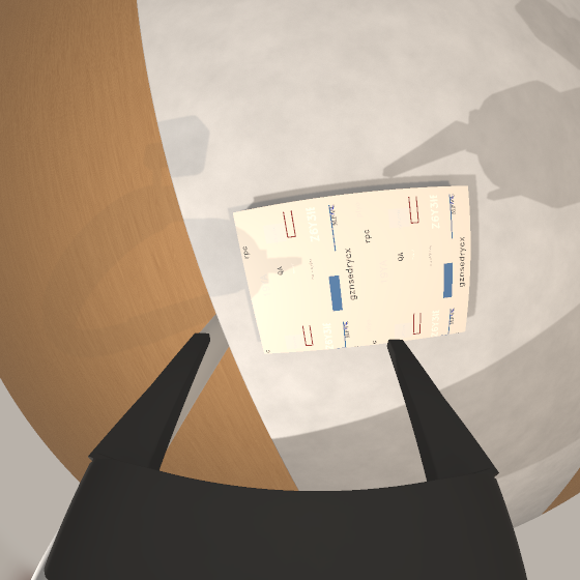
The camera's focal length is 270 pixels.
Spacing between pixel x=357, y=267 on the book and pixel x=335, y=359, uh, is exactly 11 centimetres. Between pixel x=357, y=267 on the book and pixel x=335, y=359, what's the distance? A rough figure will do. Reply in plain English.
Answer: The vector from pixel x=357, y=267 on the book to pixel x=335, y=359 has a length of 11 centimetres.
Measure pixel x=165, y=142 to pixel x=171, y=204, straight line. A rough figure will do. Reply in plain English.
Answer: From pixel x=165, y=142 to pixel x=171, y=204 it is 88 centimetres.
